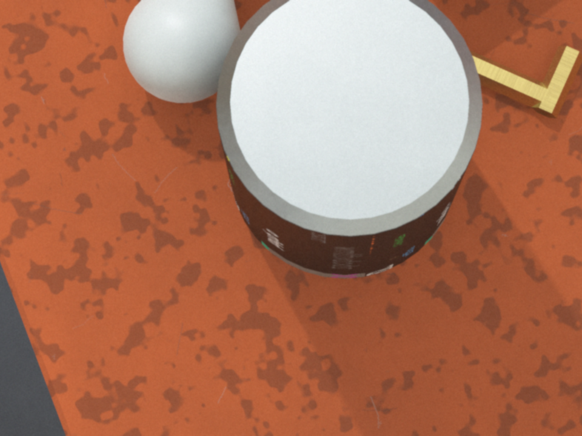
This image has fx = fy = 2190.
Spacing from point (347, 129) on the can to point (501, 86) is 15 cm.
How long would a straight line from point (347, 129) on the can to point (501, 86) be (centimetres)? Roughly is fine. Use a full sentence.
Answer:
A straight line from point (347, 129) on the can to point (501, 86) would be 15 cm long.
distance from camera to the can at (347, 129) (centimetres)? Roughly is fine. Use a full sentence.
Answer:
The scene depth at the can at (347, 129) is 75 cm.
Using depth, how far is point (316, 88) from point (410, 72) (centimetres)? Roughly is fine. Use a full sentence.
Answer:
The Euclidean distance from point (316, 88) to point (410, 72) measures 3 cm.
